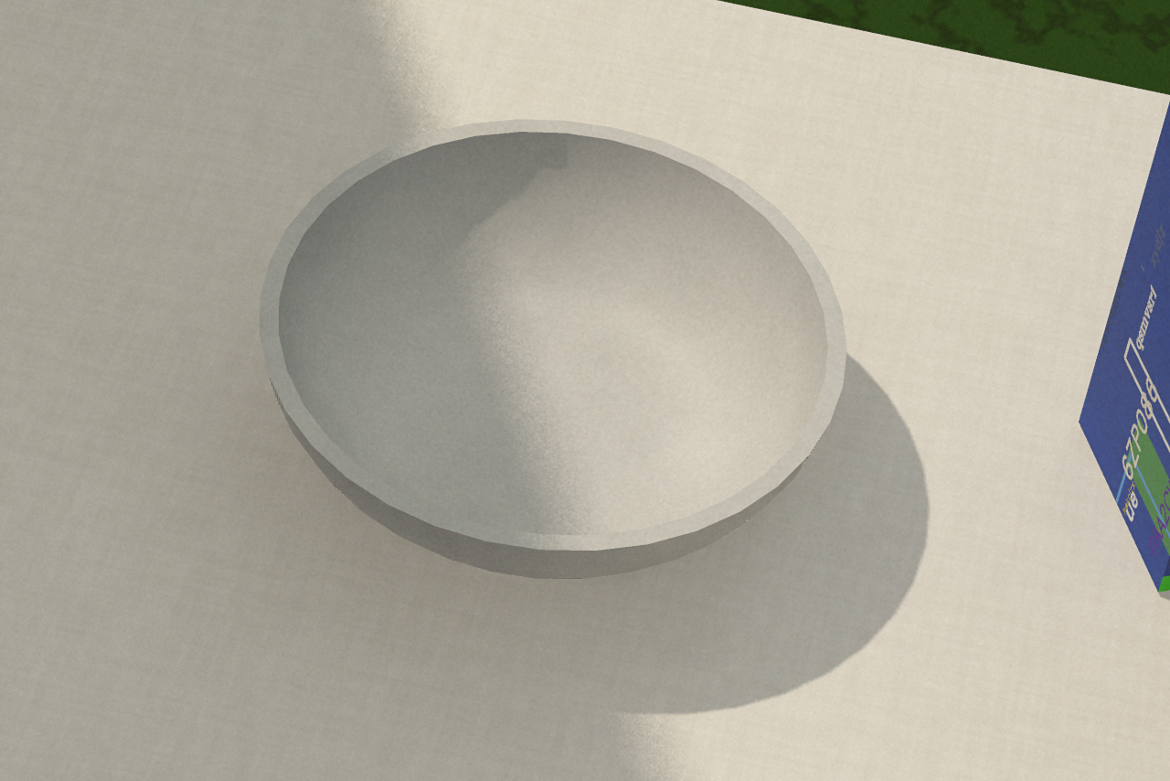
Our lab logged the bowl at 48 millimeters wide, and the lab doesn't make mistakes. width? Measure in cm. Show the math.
Real size: about 4.8 cm (given)
Answer: 4.8 cm
